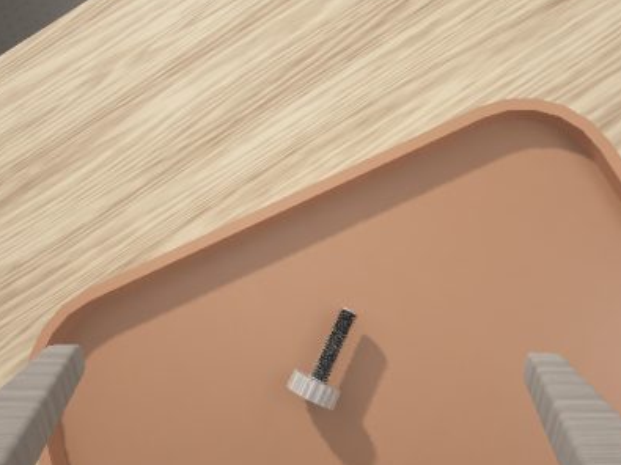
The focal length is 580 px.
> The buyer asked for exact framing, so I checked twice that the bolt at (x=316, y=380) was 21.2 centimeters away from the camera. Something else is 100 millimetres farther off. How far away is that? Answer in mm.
Going by the figure you gave, it's 312 millimetres.
